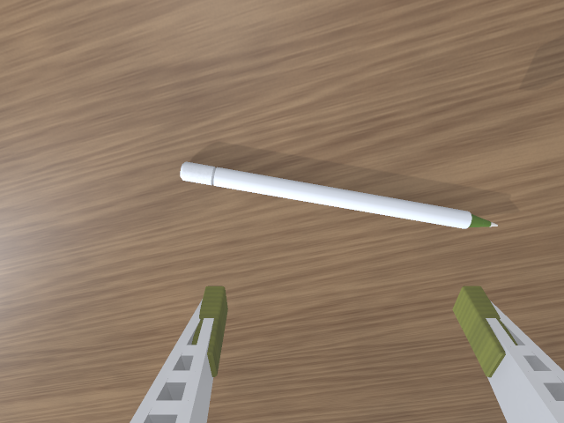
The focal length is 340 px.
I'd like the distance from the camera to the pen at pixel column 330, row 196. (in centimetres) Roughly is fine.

14

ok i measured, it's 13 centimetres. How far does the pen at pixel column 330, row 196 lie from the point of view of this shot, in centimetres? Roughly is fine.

13

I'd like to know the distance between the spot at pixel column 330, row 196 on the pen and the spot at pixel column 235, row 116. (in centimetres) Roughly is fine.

5

